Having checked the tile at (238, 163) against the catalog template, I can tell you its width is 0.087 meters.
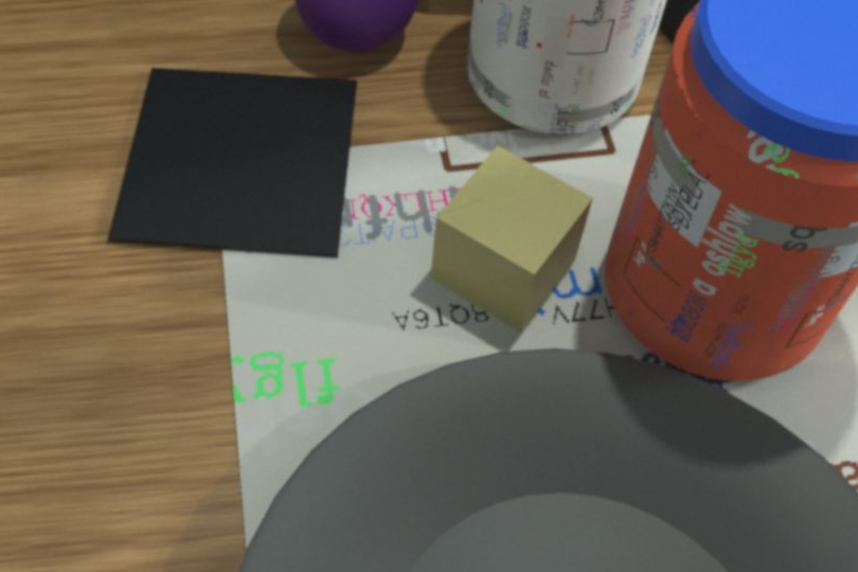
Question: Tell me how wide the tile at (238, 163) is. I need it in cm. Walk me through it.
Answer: True span = 8.7 cm (as stated)
There's nothing to calculate: the width is 8.7 cm.
